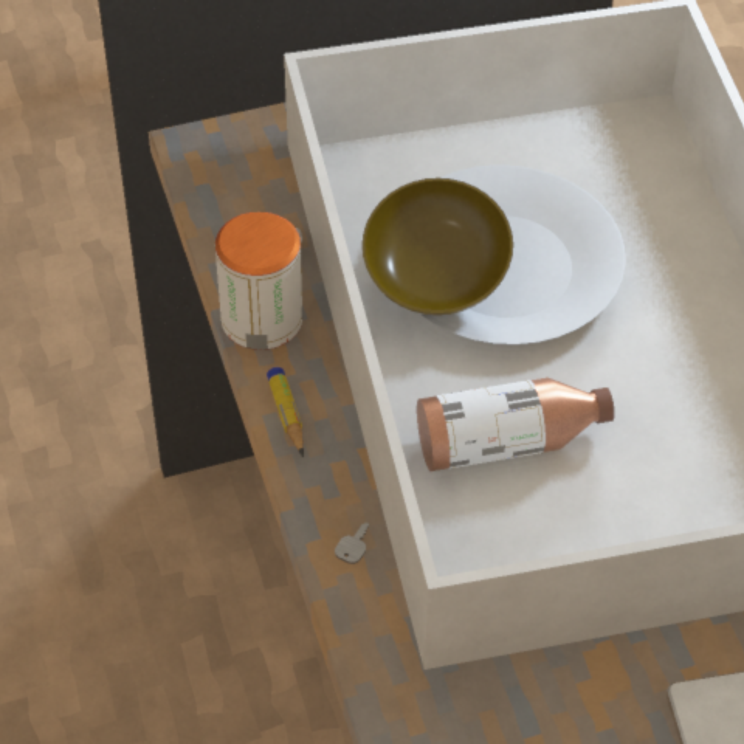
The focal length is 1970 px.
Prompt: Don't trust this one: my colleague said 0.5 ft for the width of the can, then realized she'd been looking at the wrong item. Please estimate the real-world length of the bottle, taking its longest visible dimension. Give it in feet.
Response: 0.6

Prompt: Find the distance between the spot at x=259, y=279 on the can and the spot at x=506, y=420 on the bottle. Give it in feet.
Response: 0.8

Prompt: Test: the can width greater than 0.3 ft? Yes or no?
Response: no

